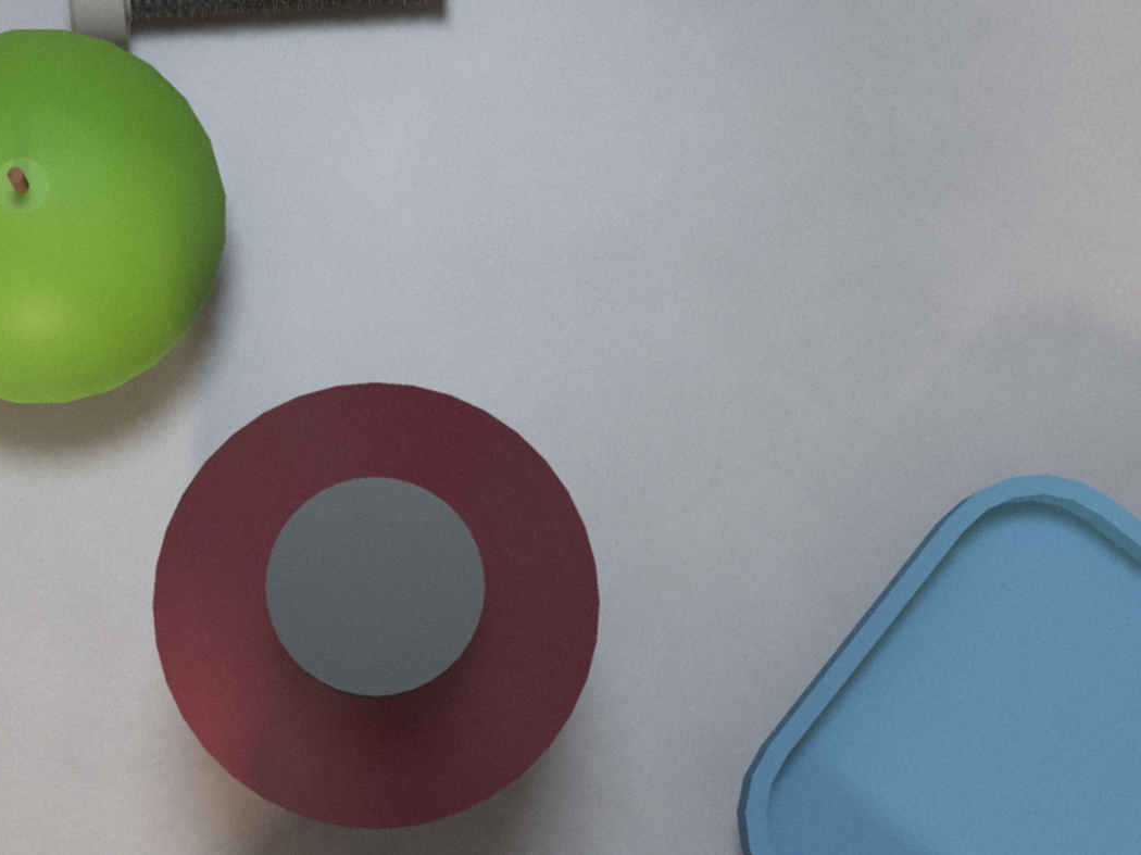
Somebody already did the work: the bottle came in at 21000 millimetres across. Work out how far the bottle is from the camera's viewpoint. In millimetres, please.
~483 millimetres
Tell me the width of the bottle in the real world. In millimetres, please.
That 21000 millimetres doesn't fit this picture. I'd estimate 66 millimetres.
